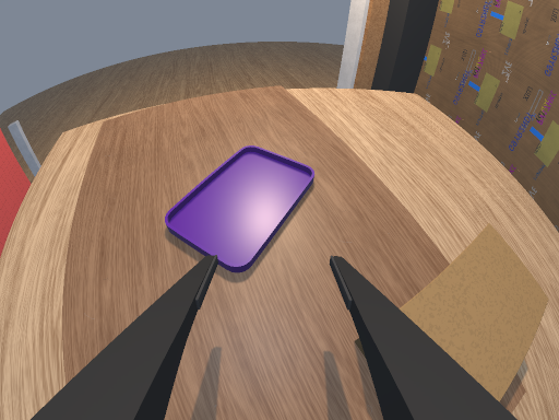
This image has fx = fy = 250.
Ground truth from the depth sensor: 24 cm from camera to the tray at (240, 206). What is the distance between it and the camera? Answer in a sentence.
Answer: Seen from the camera, the tray at (240, 206) lies at a depth of 24 cm.
